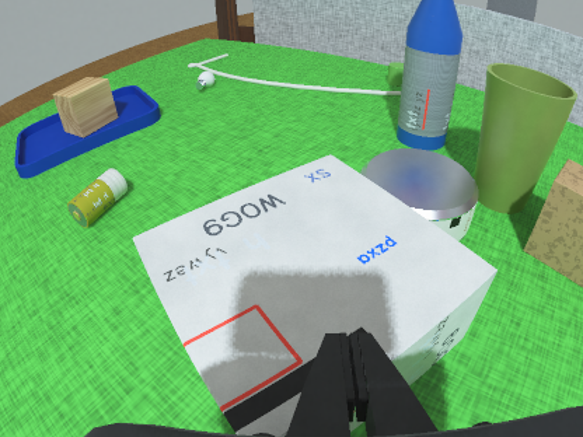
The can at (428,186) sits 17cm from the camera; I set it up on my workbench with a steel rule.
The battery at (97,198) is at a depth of 20cm.
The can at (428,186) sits 17cm from the camera.
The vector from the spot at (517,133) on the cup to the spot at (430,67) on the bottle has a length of 8cm.
